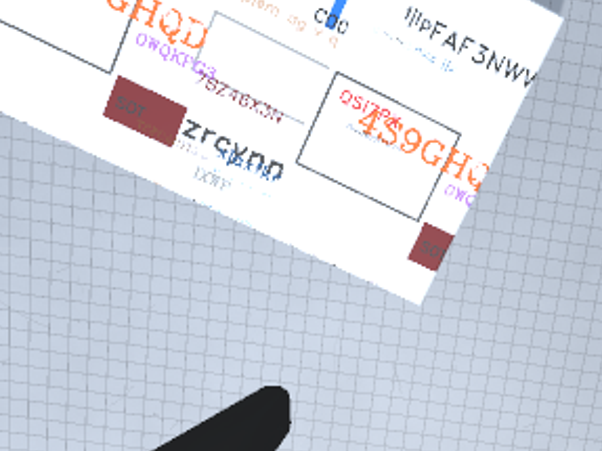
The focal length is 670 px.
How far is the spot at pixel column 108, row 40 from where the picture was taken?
28.1 centimetres.

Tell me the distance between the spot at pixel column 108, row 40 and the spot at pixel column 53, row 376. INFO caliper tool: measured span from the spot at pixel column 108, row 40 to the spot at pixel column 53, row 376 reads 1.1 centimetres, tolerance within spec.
About 16.2 centimetres, going by the photo. Is 1.1 centimetres a typo?

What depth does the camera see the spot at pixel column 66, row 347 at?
35.3 centimetres.

